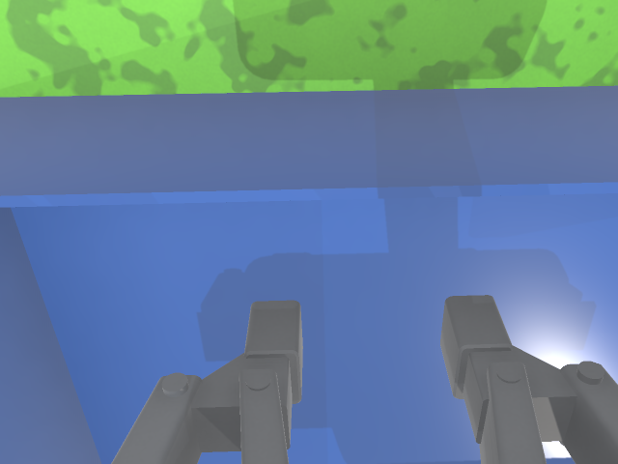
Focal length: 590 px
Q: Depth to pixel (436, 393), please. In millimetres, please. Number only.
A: 188
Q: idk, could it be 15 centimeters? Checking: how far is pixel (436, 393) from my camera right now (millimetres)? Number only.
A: 188
